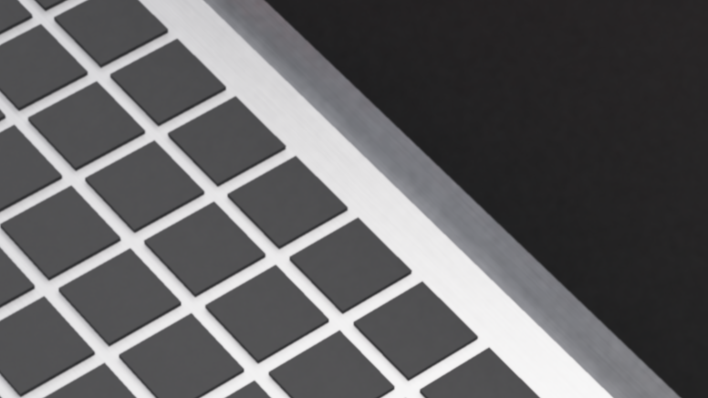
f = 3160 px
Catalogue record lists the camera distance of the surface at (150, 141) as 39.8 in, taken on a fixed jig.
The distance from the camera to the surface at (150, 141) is 39.8 in.
